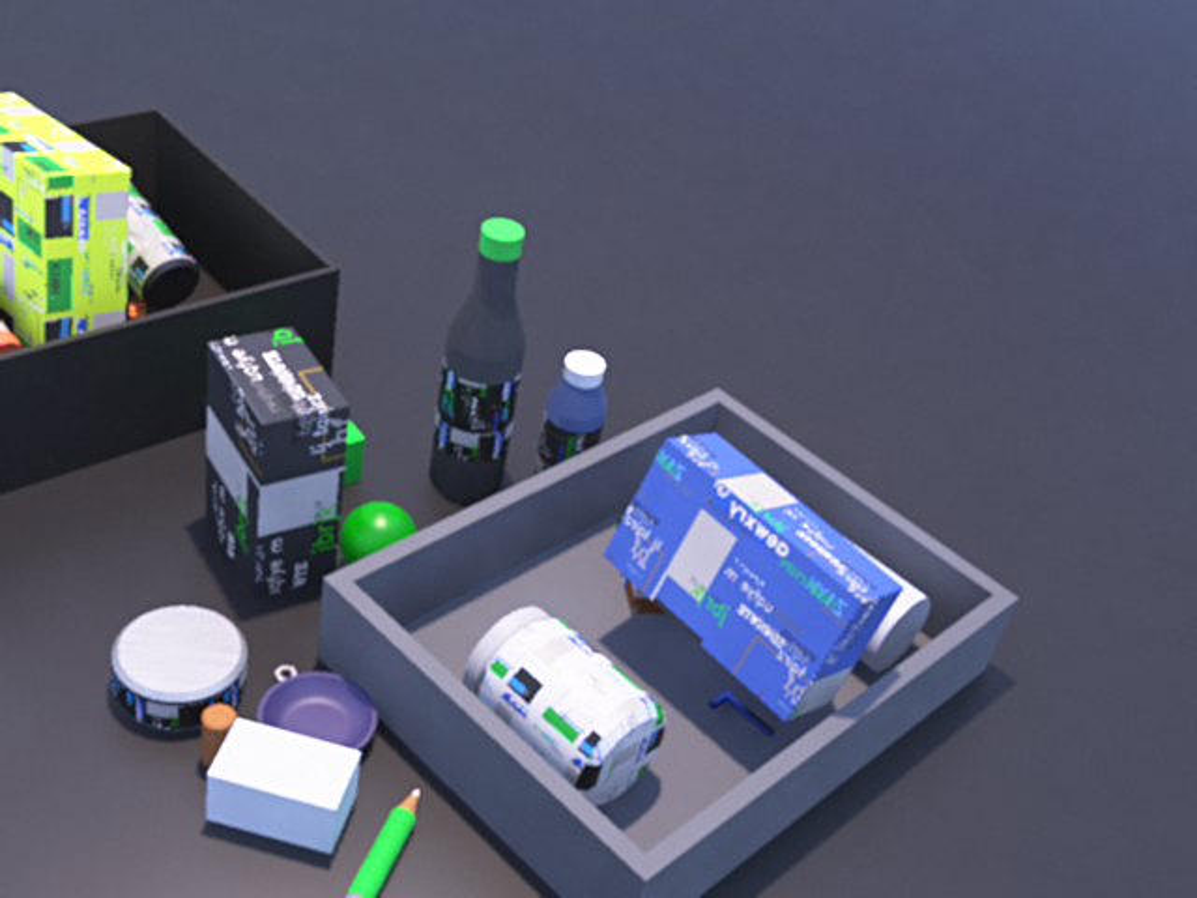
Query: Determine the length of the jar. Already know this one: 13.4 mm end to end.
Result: I think there's been a mix-up: it looks like 13.4 cm, not 13.4 mm.
